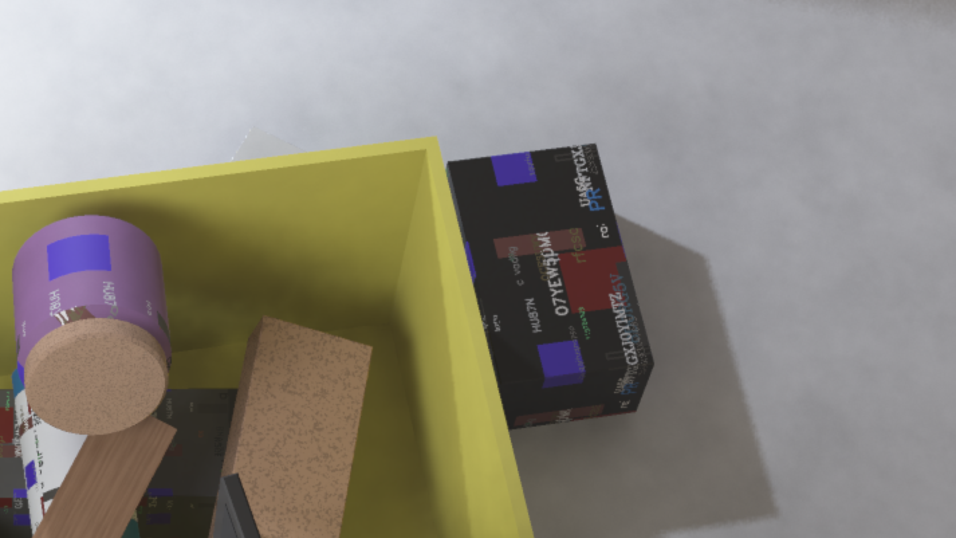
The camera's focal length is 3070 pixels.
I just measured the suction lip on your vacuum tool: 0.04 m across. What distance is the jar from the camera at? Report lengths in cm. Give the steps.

Actual size ~ 8.1 cm
Edges: (16, 331), (167, 319)
Apparent size = sqrt((167 - 16)**2 + (331 - 319)**2) = 151 px
Distance from the camera = focal length * actual size / apparent size = 3070 * 8.1 / 151 = 164.7 cm
